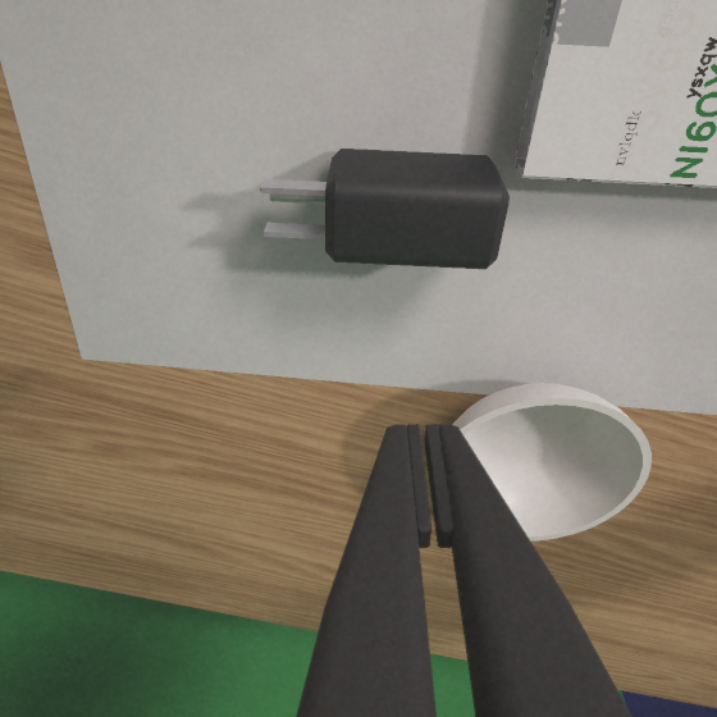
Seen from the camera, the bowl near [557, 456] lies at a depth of 24 centimetres.
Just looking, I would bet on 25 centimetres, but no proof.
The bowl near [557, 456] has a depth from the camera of 24 centimetres.
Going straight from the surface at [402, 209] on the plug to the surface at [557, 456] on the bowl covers 14 centimetres.
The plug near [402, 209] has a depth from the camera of 14 centimetres.
